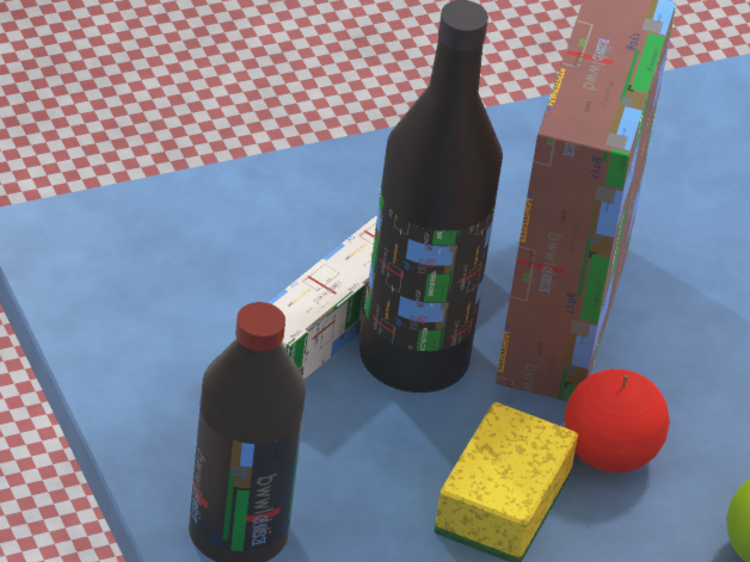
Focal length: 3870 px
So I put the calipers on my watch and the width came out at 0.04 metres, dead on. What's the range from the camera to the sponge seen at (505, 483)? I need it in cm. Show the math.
Physical size ≈ 6.8 cm
Edge pixels: (460, 457), (551, 508)
Apparent size = √((551 − 460)² + (508 − 457)²) = 104 px
Depth = focal length × physical size ÷ apparent size = 3870 × 6.8 ÷ 104 = 253.0 cm
